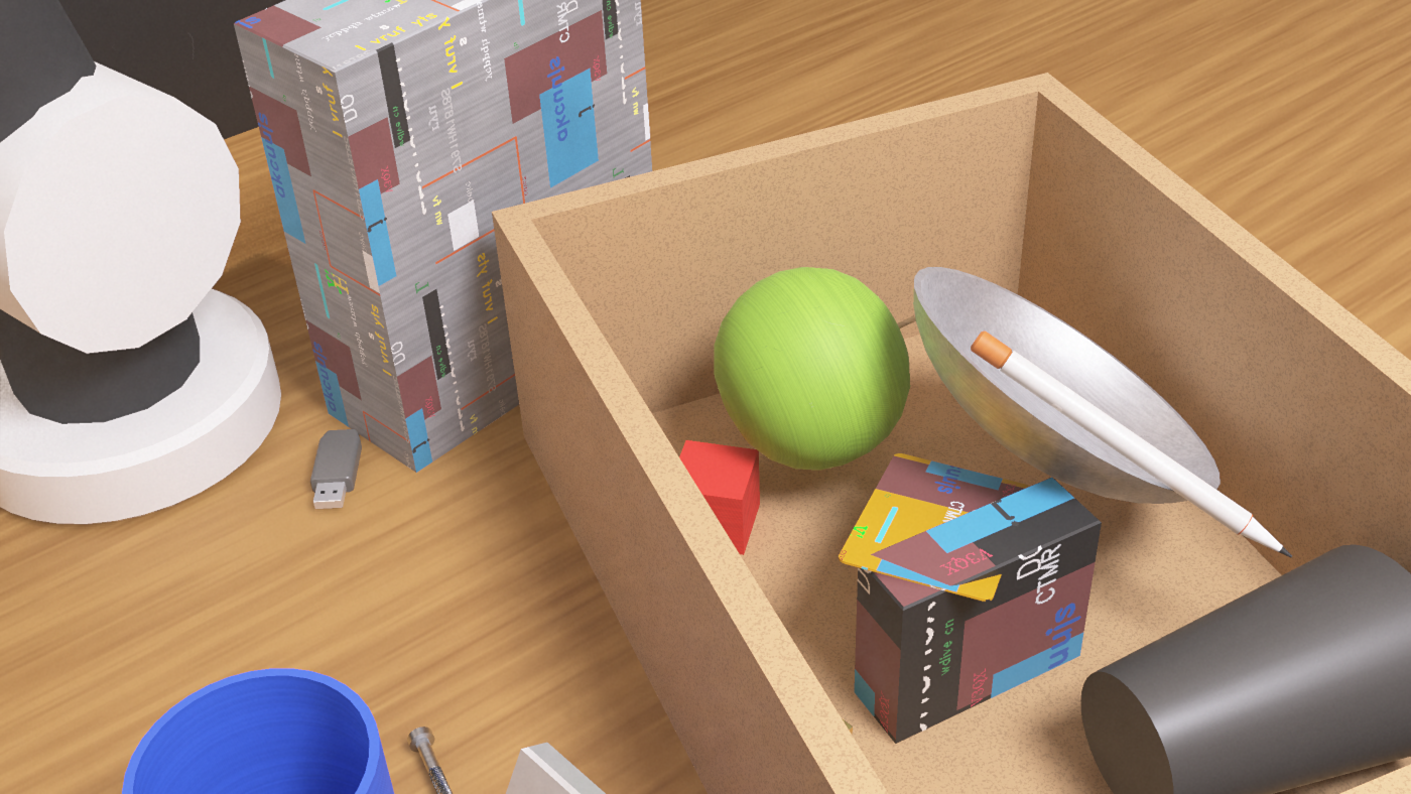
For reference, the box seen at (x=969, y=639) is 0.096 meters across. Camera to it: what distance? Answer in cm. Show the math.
Actual size = 9.6 cm (your figure)
Endpoints: (854, 662), (1096, 547)
Apparent size = √((1096 - 854)² + (662 - 547)²) = 268 px
Focal length ≈ 1620 px
Depth = focal length × actual size / apparent size = 1620 × 9.6 / 268 = 58.0 cm
